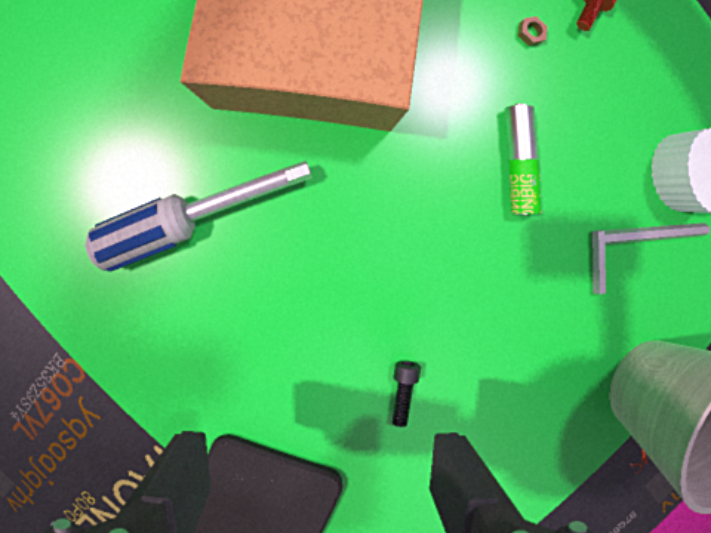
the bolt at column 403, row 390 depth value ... 219 mm
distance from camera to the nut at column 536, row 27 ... 208 mm
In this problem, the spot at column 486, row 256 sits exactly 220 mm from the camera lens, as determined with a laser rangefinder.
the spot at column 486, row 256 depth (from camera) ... 220 mm
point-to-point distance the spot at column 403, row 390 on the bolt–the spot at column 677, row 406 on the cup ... 125 mm
